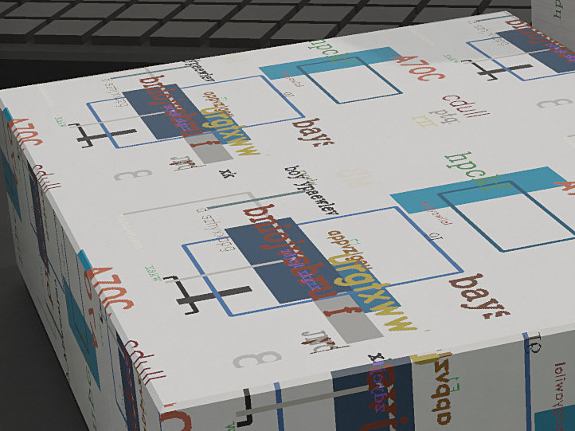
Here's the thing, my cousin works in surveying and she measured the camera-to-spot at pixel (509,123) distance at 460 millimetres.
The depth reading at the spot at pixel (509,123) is 460 millimetres.
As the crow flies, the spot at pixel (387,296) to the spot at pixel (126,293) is 54 millimetres.
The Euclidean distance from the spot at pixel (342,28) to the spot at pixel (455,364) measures 359 millimetres.
